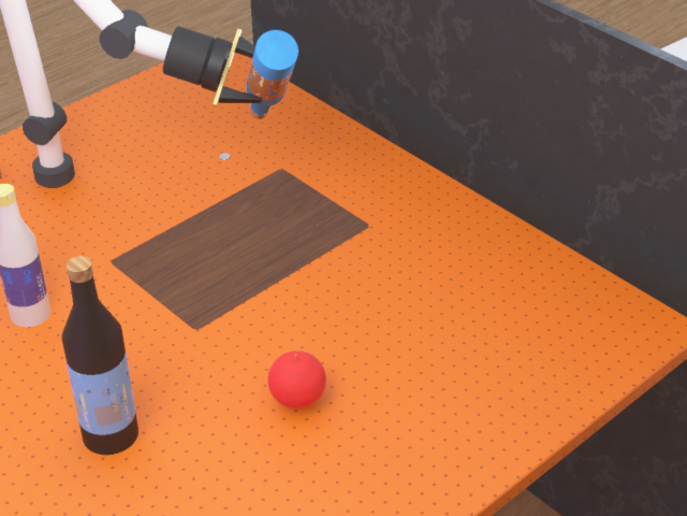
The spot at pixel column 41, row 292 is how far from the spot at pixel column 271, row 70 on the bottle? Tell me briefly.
Just about 0.47 metres.
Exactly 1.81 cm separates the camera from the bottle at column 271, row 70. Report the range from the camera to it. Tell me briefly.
About 1.81 metres, going by the photo. Is 1.81 cm a typo?
